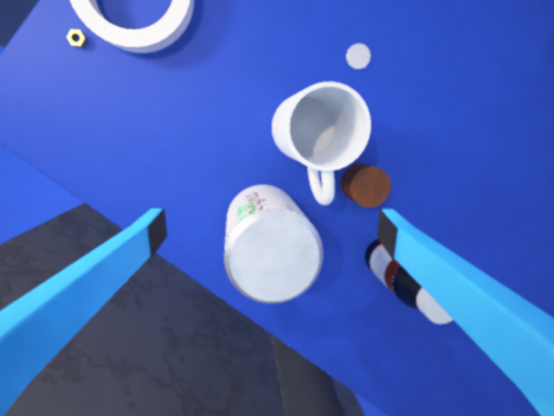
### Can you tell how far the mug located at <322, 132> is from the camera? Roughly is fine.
Roughly 33 cm.

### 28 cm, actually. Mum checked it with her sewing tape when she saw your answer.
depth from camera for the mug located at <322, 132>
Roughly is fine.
28 cm.

